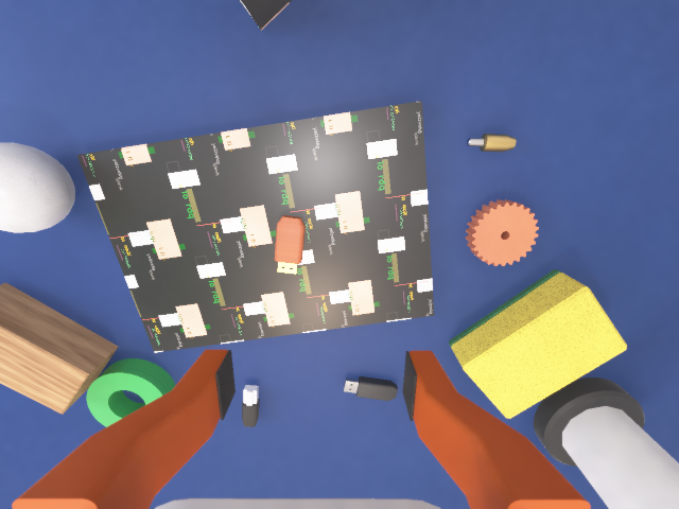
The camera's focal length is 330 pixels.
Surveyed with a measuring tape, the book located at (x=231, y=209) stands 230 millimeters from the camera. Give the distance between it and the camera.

230 millimeters

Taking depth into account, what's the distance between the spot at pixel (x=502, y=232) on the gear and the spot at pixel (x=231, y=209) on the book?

194 millimeters

